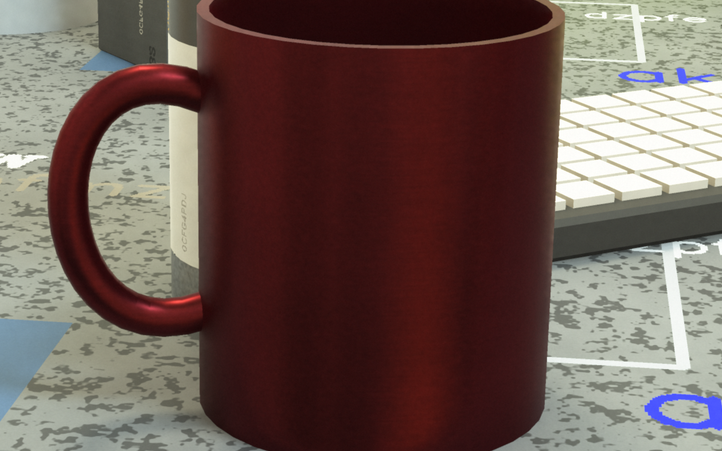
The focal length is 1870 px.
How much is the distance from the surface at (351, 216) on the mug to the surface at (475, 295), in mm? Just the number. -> 36
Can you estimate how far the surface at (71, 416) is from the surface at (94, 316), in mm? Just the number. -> 71
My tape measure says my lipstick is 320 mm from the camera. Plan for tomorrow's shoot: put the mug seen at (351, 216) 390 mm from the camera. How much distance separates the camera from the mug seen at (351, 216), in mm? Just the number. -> 423
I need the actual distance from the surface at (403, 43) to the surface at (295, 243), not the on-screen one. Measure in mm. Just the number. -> 90
